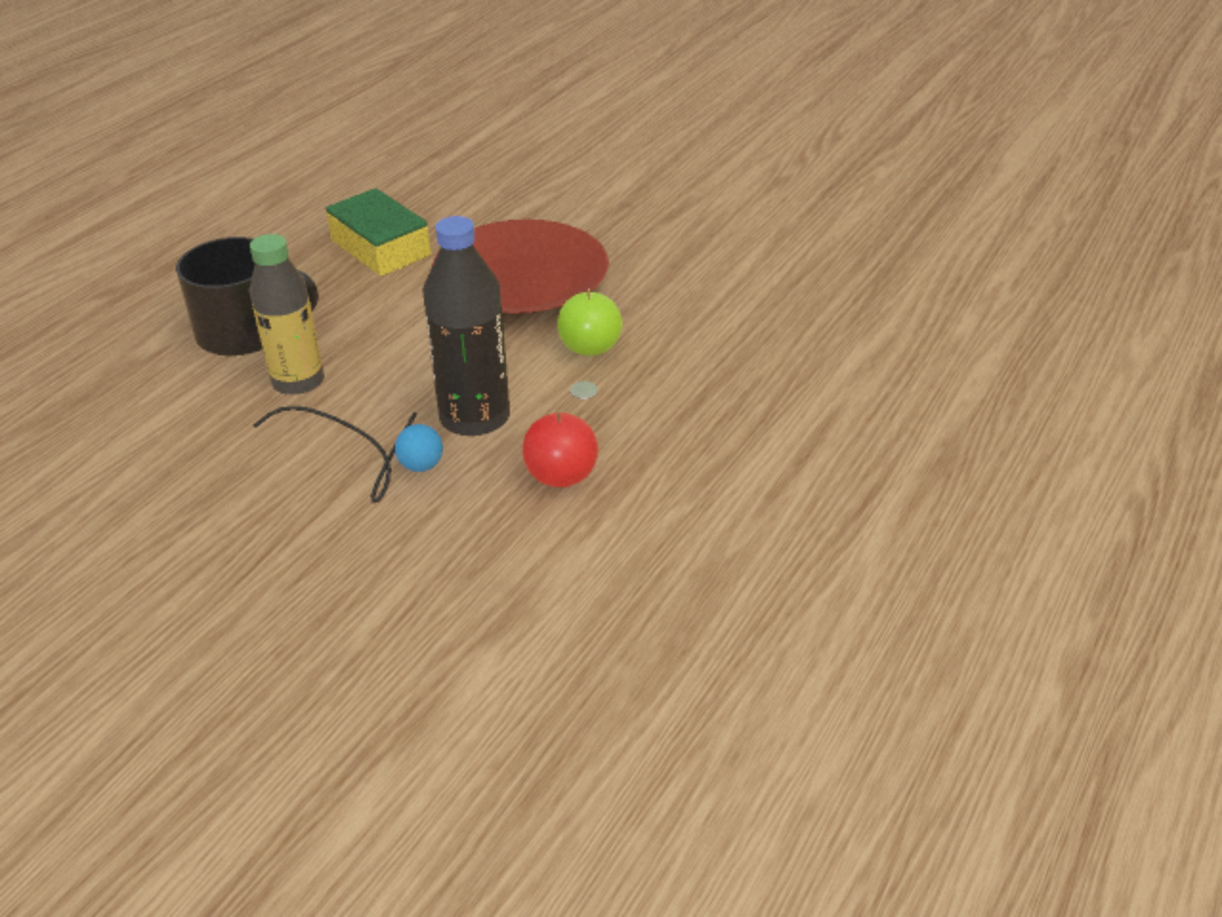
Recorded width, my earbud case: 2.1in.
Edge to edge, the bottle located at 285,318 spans 1.9in.
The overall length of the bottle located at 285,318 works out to 5.8in.
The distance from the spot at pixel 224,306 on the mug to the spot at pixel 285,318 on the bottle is 3.9in.
